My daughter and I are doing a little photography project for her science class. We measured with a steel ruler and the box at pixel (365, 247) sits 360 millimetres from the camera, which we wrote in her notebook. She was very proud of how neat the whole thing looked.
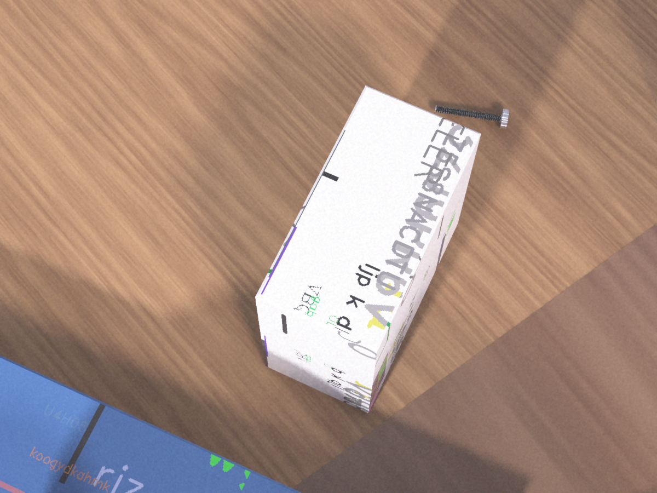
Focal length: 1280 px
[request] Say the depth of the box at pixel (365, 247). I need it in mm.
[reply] 360
